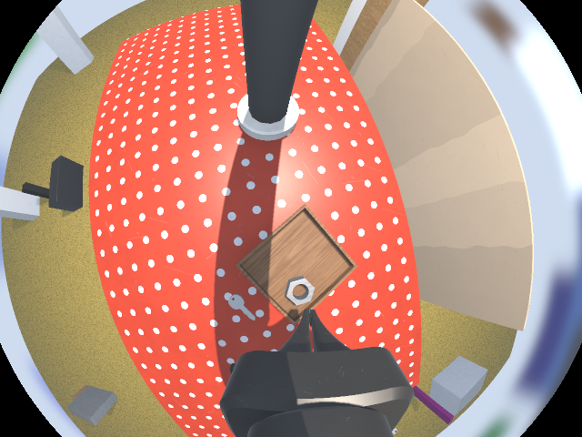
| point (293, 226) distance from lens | 25.7cm |
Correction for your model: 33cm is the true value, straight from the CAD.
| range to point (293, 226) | 33cm |
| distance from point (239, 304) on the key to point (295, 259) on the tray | 12.3cm |
